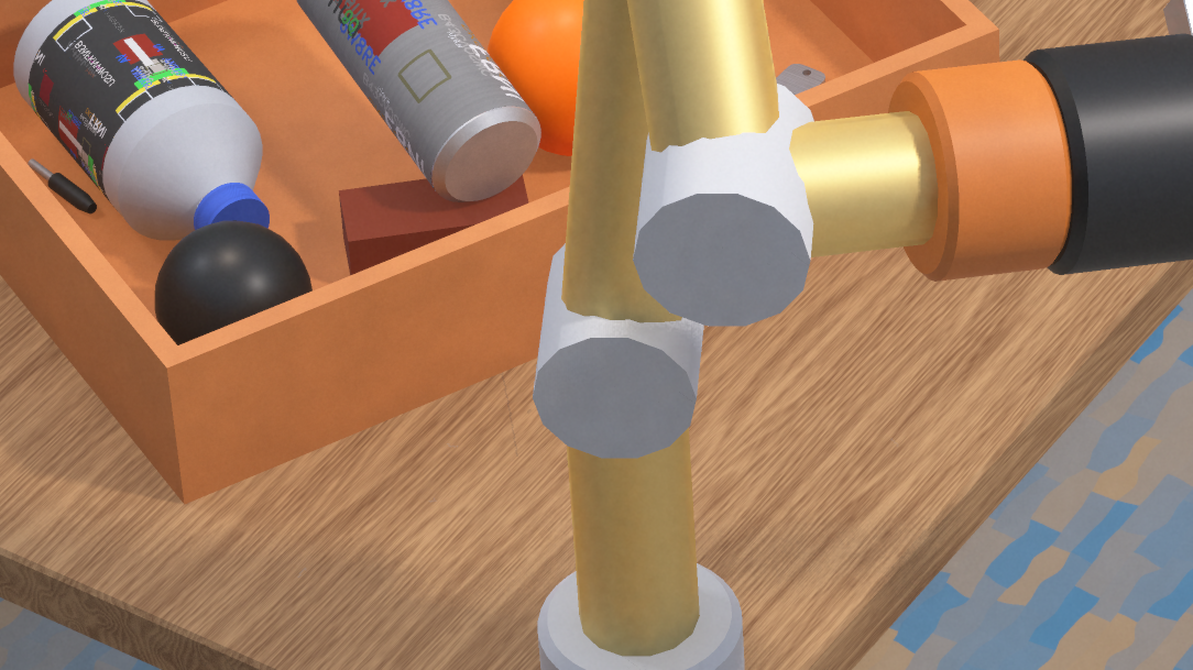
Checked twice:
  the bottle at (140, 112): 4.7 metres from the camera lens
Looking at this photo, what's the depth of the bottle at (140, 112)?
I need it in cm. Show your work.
Distance ≈ 470.0 cm (as stated)
Answer: 470.0 cm
